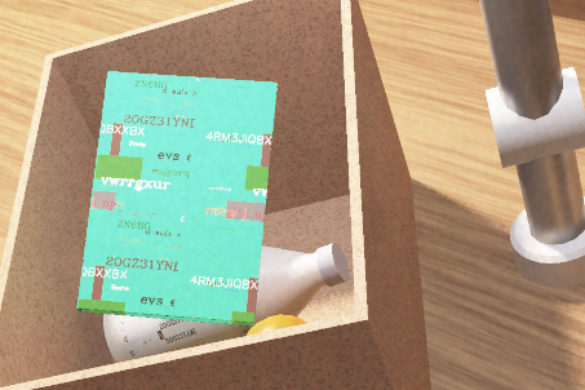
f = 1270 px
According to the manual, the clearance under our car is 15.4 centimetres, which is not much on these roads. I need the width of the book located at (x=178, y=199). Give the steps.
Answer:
Distance from the camera ≈ 93.9 cm
Endpoints: (94, 189), (265, 205)
Span in pixels = √((265 - 94)² + (205 - 189)²) = 172 px
Physical span = distance from the camera × span in pixels / focal length = 93.9 × 172 / 1270 = 12.7 cm
